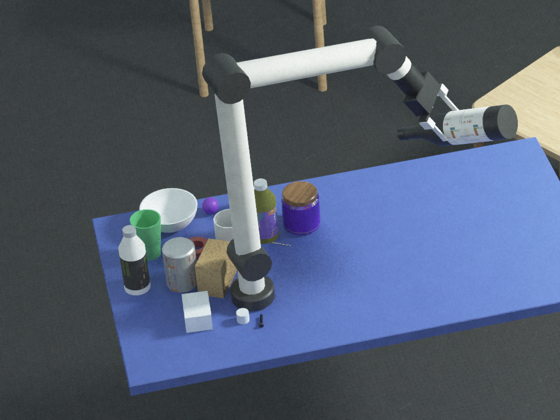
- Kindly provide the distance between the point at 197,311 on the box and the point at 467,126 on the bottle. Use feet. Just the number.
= 2.4
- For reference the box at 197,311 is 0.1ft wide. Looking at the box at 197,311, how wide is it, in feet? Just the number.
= 0.1
